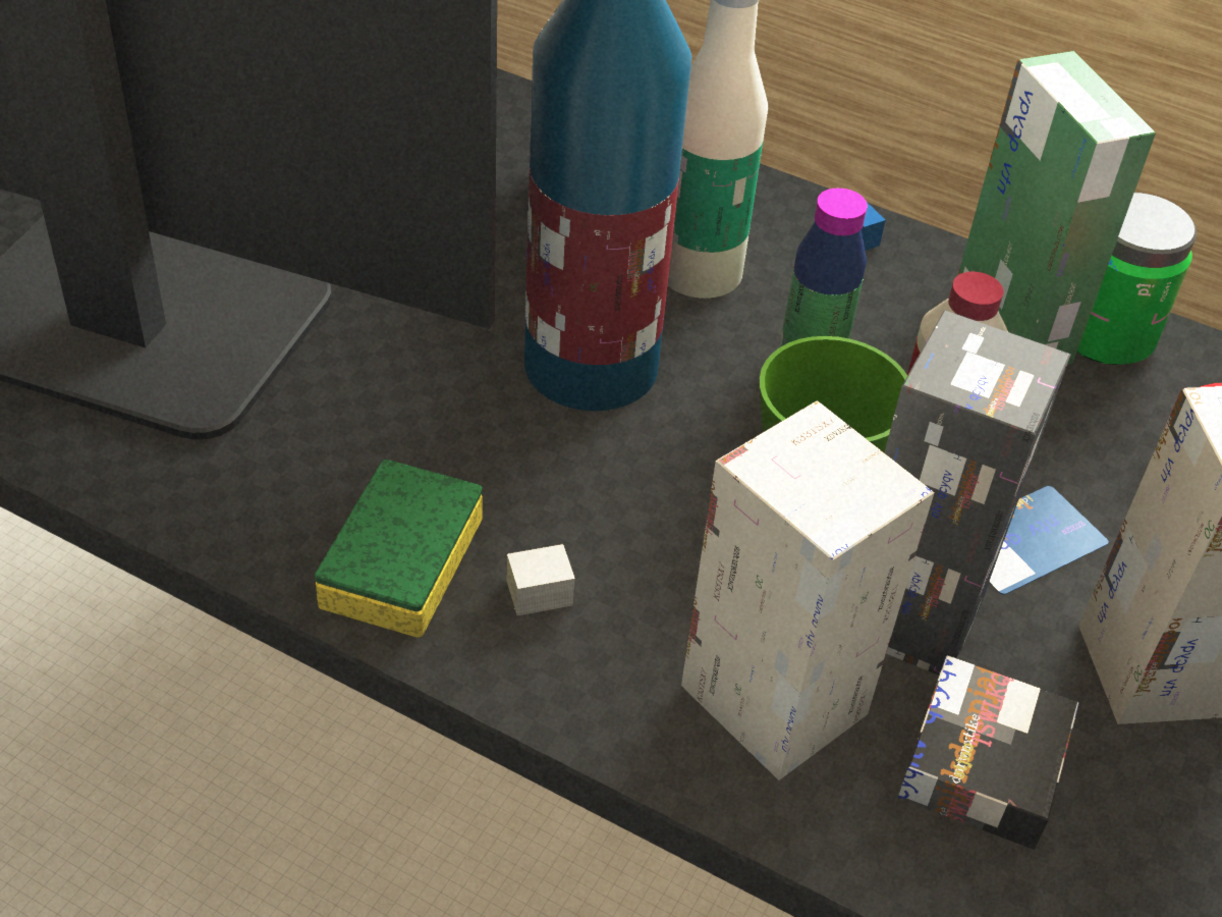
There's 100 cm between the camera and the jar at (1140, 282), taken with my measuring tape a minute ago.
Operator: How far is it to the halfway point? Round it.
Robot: 50 cm.
